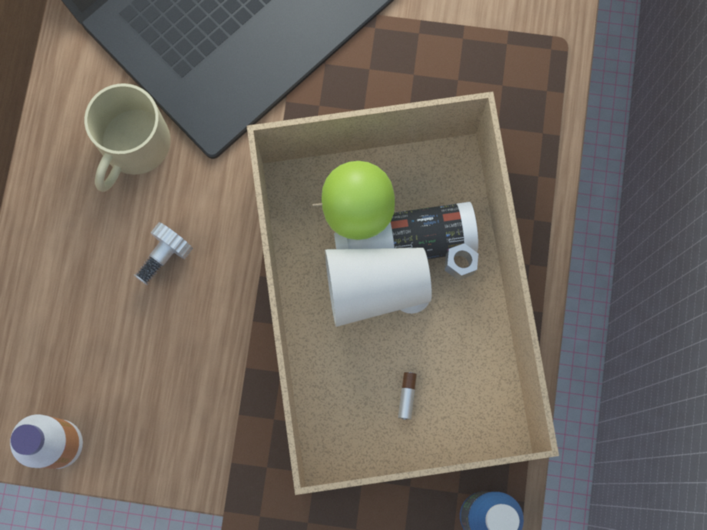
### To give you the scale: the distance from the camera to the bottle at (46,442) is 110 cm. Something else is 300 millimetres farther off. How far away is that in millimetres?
Going by the figure you gave, it's 1400 millimetres.

